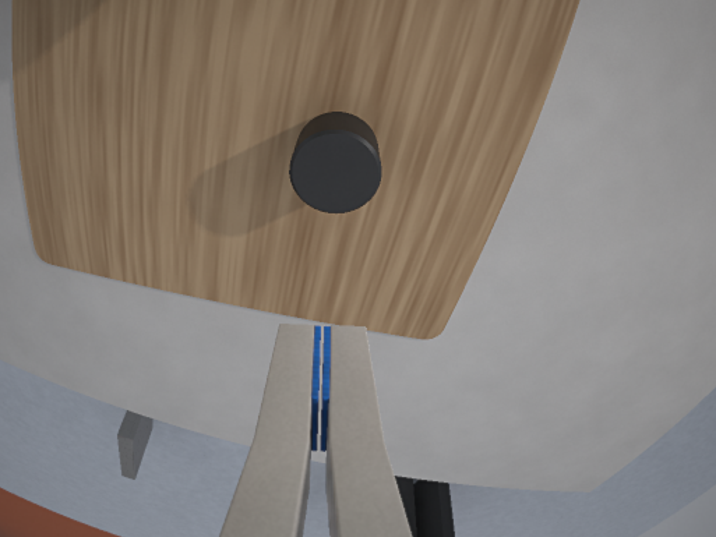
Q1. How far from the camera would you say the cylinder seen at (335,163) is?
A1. 17.4 centimeters

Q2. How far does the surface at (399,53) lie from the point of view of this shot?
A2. 17.4 centimeters

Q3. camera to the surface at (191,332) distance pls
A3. 27.3 centimeters

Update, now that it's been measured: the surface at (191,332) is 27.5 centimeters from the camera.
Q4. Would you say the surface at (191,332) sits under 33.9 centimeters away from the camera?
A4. yes

